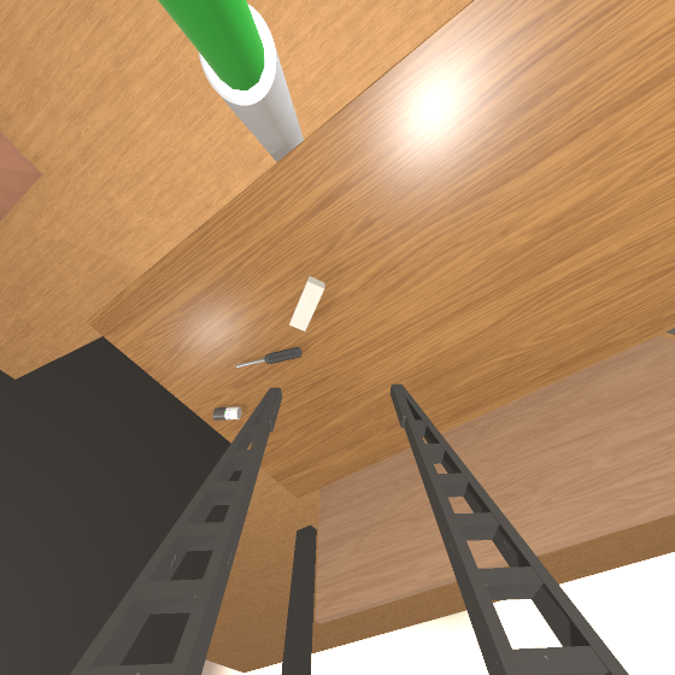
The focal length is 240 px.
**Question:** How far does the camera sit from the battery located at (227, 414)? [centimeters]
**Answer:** Looks like 50.3 cm.

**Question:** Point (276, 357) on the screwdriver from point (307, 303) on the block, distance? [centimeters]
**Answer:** Estimated: 13.2 cm.

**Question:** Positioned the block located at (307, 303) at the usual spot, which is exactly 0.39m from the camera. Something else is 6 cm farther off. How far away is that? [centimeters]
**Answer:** That would be 45 cm.

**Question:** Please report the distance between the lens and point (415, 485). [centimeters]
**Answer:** That's 64.5 cm.

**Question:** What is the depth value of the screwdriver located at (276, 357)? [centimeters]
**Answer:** 45.8 cm.

